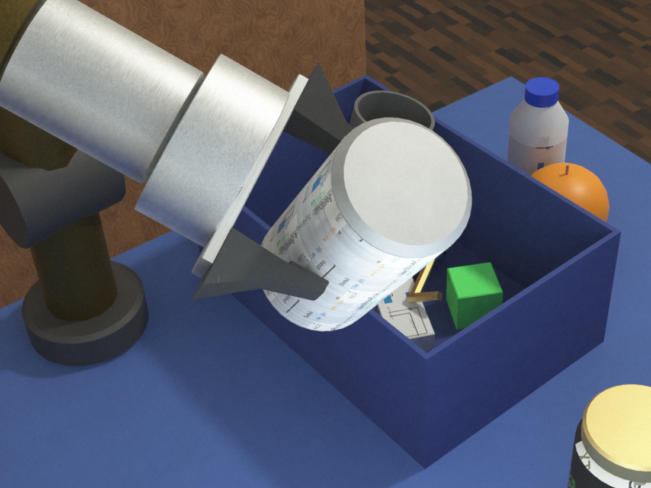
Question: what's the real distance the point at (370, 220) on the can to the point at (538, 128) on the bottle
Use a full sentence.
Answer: The segment joining the point at (370, 220) on the can and the point at (538, 128) on the bottle has a length of 57.7 centimetres.

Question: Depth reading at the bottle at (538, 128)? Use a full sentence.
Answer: The camera is separated from the bottle at (538, 128) by 101.7 centimetres.

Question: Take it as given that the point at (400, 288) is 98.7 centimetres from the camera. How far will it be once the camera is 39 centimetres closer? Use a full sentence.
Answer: That would be 59.7 centimetres.

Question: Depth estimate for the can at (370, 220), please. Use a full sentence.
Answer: The camera depth at the can at (370, 220) is 50.3 centimetres.

